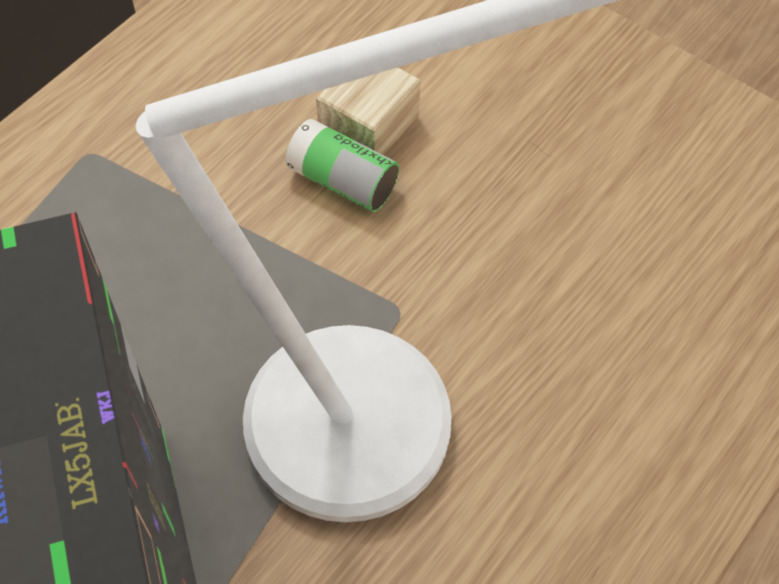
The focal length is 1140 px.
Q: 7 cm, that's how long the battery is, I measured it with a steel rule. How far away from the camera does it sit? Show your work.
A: Actual span: about 7.0 cm (from the question)
Opposite edges: (292, 139), (391, 190)
Apparent span = sqrt((391 - 292)^2 + (190 - 139)^2) = 111 px
Distance = focal length * actual span / apparent span = 1140 * 7.0 / 111 = 71.9 cm
